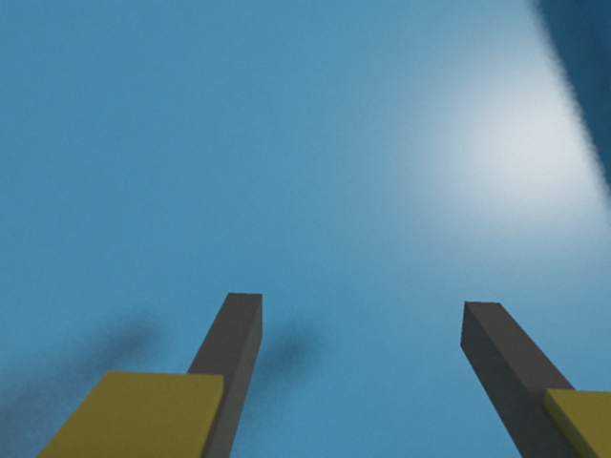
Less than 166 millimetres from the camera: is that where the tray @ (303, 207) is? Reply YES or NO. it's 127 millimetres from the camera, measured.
YES

